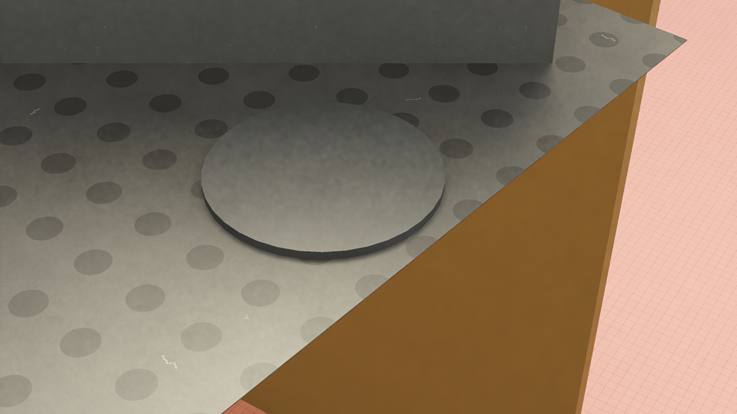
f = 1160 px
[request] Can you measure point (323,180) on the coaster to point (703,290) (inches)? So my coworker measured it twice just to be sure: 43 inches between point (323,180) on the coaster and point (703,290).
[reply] 43 inches.
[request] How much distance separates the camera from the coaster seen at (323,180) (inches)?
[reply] 14.3 inches.
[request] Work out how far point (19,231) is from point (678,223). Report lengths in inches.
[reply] 48.1 inches.
